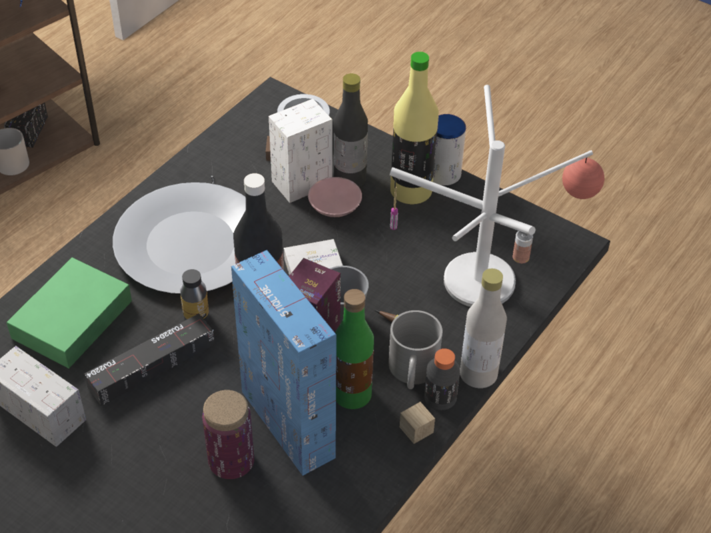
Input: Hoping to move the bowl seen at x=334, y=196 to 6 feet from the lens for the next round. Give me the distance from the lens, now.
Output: around 7.3 feet
